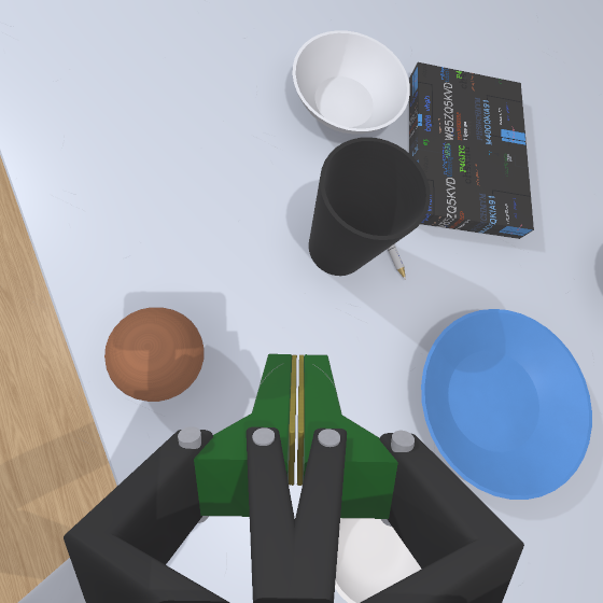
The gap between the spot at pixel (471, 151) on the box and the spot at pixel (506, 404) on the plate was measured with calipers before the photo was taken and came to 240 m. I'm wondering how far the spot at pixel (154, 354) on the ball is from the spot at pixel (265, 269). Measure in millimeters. Roughly 131 millimetres.
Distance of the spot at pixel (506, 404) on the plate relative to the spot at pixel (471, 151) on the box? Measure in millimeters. Roughly 239 millimetres. The 240 m figure must have the wrong number or unit.
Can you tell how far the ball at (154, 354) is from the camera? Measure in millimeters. Roughly 268 millimetres.
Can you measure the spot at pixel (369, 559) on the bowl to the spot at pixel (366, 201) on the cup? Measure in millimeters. Roughly 278 millimetres.
